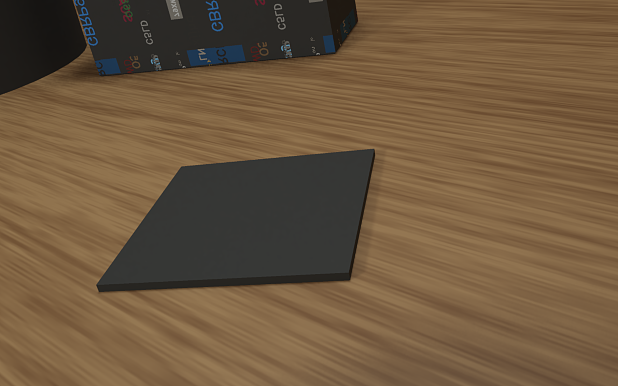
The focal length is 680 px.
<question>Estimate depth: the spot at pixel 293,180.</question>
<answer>26.6 cm</answer>
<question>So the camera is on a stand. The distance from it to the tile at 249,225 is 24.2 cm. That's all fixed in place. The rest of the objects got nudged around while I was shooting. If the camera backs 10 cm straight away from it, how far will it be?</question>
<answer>34.2 cm</answer>
